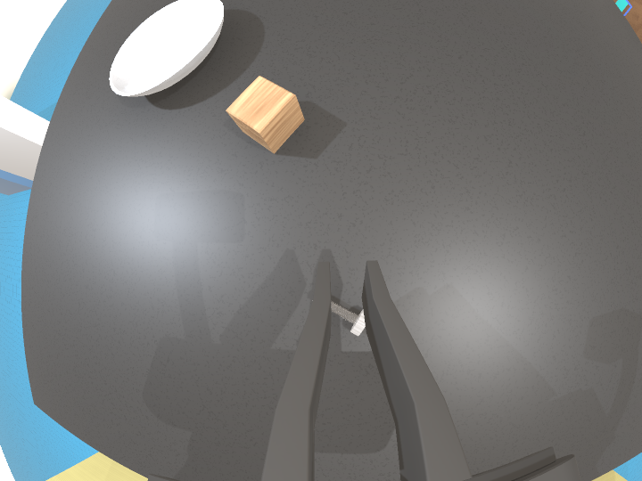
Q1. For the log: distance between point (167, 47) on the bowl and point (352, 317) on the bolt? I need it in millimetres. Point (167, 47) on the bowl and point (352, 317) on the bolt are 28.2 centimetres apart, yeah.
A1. 282 mm

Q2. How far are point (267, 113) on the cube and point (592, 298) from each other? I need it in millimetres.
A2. approx. 247 mm

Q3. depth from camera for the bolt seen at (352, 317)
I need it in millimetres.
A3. approx. 147 mm

